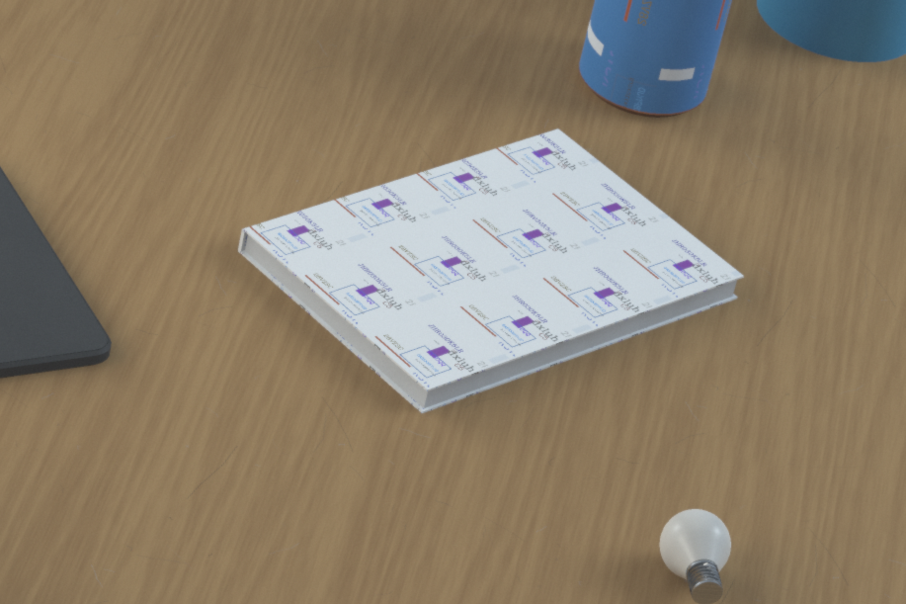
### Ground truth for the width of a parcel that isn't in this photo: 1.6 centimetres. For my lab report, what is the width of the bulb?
3 centimetres

